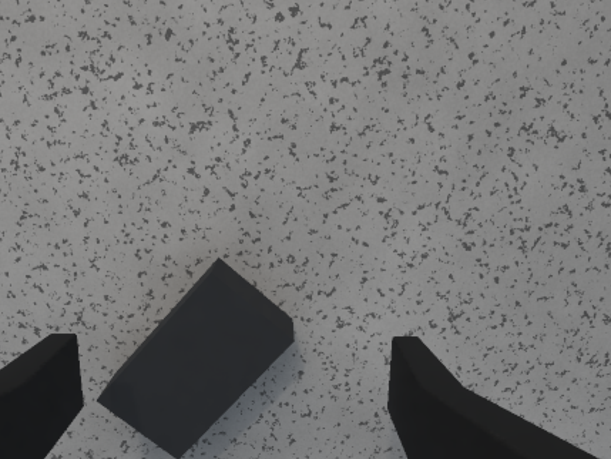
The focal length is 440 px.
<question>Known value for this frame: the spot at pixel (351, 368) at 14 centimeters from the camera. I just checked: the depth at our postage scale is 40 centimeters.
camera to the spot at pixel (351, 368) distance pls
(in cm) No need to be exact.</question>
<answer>14 centimeters</answer>
